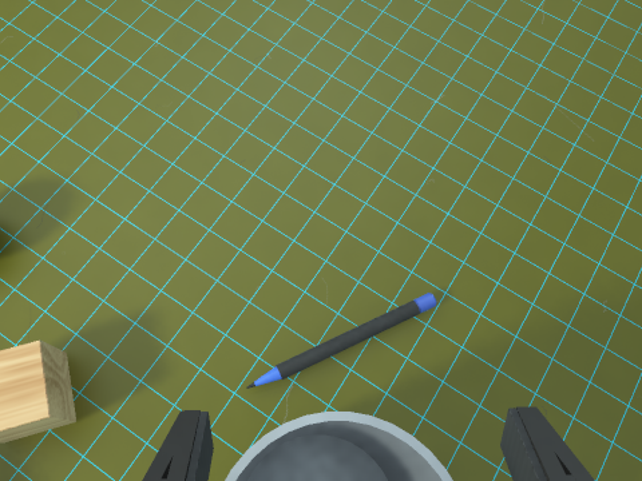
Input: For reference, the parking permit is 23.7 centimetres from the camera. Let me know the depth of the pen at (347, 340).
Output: 29.5 centimetres, roughly.
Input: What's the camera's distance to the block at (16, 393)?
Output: Approximately 24.8 centimetres.
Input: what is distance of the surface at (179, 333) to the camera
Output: Depth: 29.8 centimetres.
